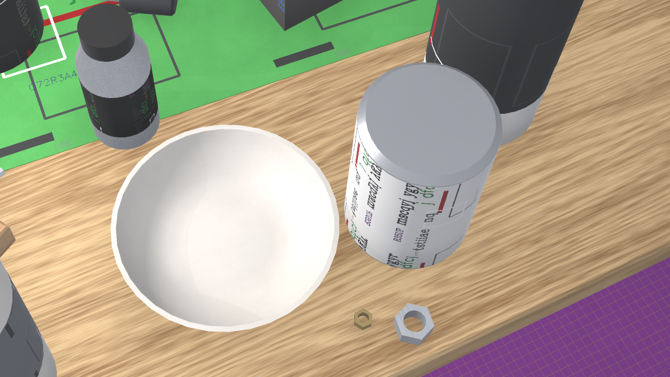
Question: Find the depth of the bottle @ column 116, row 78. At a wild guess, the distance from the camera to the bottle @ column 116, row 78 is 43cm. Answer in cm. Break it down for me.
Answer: True size ≈ 4.0 cm
Edge pixels: (80, 83), (151, 69)
Size in pixels = √((151 − 80)² + (83 − 69)²) = 72 px
Focal length ≈ 1040 px
Depth = focal length × true size ÷ size in pixels = 1040 × 4.0 ÷ 72 = 57.8 cm
